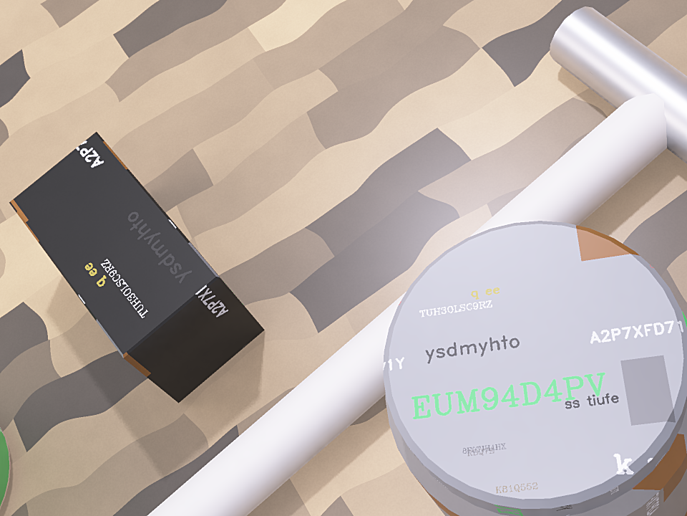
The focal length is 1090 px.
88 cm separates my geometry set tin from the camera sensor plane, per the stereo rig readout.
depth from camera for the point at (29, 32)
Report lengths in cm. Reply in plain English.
Roughly 57.4 cm from the viewpoint.

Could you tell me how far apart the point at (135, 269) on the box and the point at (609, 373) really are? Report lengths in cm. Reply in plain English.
20.9 cm or so.

